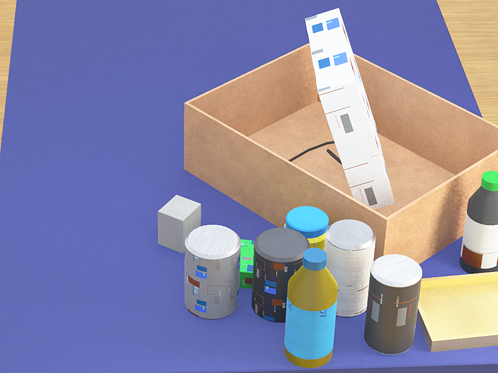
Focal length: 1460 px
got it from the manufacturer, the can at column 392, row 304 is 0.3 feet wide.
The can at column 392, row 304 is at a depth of 8.5 feet.
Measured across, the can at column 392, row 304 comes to 0.3 feet.
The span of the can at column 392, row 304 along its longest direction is 0.6 feet.
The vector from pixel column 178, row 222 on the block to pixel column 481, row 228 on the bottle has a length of 1.9 feet.
